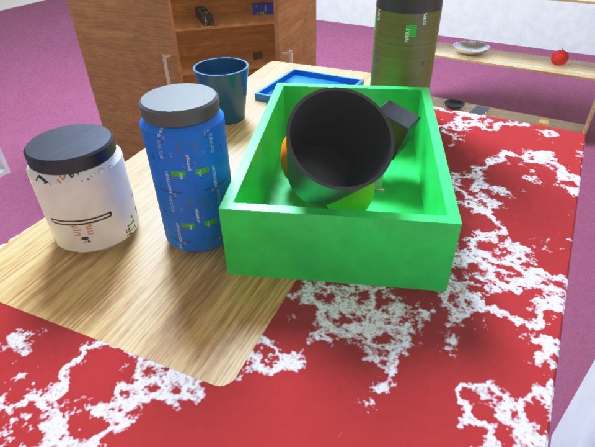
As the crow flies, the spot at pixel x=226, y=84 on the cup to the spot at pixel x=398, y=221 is 15 inches.
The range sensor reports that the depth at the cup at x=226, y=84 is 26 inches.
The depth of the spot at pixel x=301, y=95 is 25 inches.
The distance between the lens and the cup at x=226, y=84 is 26 inches.
